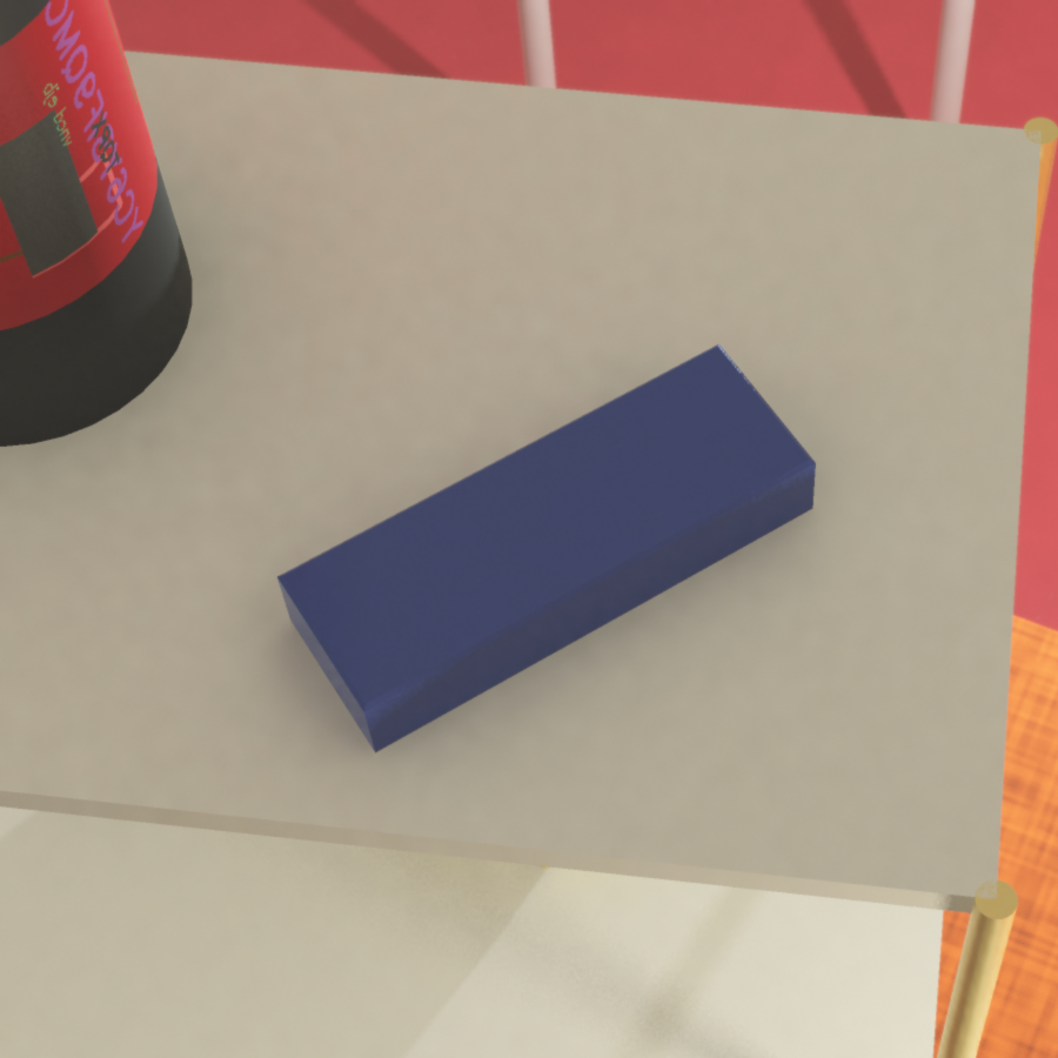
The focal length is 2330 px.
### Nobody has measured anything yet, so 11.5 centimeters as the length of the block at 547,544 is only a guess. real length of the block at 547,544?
10.7 centimeters

